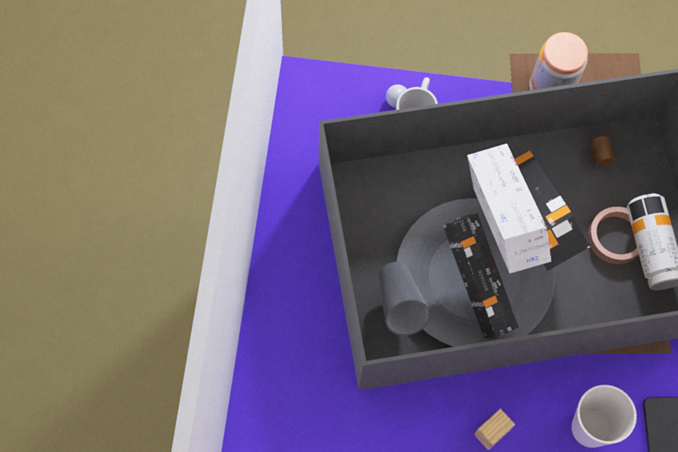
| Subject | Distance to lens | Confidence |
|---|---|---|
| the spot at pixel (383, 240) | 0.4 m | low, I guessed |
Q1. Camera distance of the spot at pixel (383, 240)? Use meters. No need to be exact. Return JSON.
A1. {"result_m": 2}

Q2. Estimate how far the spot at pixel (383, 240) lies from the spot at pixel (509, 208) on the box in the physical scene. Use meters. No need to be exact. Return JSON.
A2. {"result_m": 0.3}

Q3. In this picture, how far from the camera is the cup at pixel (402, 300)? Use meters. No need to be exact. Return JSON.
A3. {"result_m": 1.9}

